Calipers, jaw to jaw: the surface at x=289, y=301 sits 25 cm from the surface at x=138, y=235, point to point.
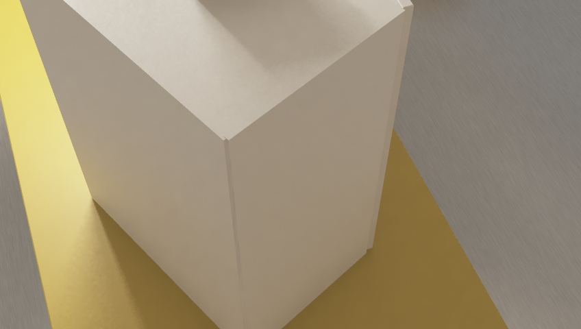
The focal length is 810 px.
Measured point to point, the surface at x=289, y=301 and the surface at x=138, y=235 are 25 cm apart.
